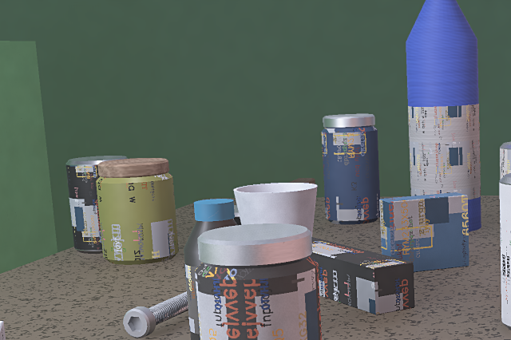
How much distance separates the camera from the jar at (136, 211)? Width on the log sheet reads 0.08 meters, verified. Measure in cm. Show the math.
Actual span = 8.0 cm (your figure)
Endpoints: (99, 214), (175, 208)
Span in the image = sqrt((175 - 99)^2 + (214 - 208)^2) = 76 px
Focal length: about 1070 px
Distance = focal length * actual span / span in the image = 1070 * 8.0 / 76 = 112.6 cm
